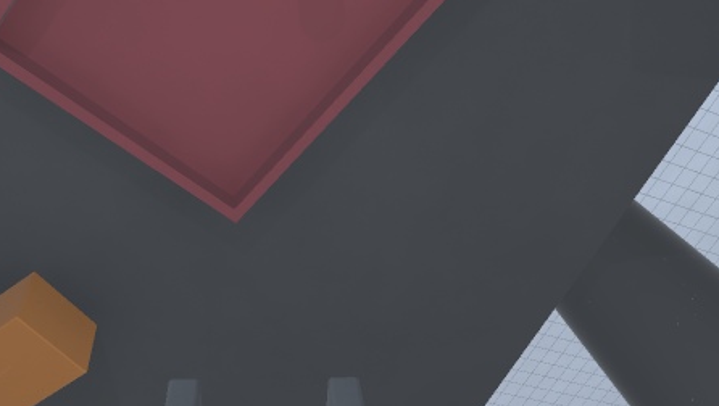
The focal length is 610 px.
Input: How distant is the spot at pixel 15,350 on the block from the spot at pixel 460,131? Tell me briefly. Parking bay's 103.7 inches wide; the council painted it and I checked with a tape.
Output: Around 6.9 inches, point to point.
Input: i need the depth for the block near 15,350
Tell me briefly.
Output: 8 inches, roughly.
